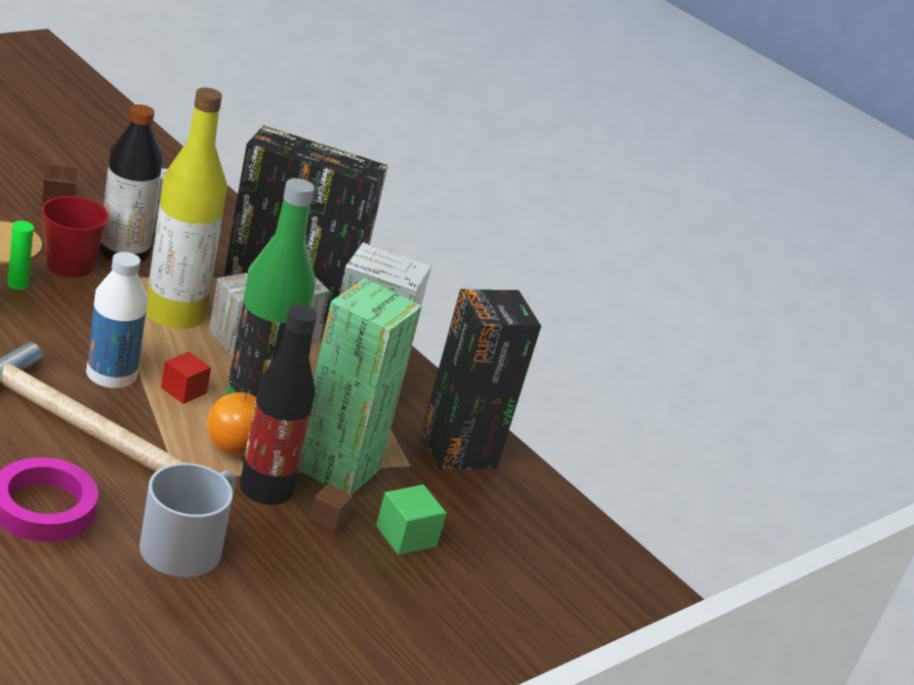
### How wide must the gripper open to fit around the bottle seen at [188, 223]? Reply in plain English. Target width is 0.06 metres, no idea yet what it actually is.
The span of the bottle seen at [188, 223] from edge to edge is 0.07 metres.

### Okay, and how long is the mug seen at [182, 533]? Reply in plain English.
The true length of the mug seen at [182, 533], not its pixel size, is 0.12 metres.

